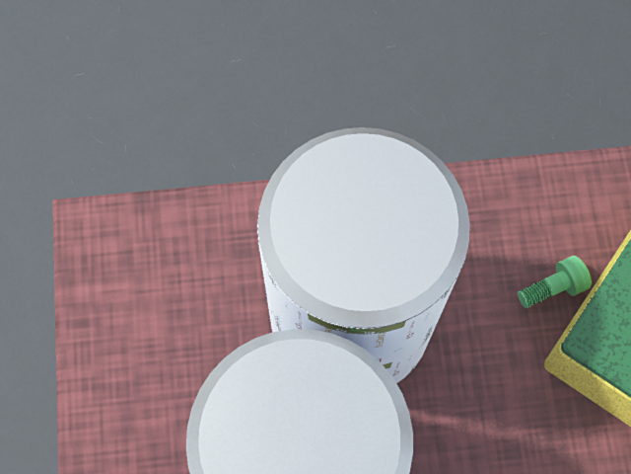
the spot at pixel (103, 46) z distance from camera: 52.8 in
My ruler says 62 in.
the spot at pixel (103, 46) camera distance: 62 in
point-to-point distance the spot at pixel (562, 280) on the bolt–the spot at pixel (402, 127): 41 in
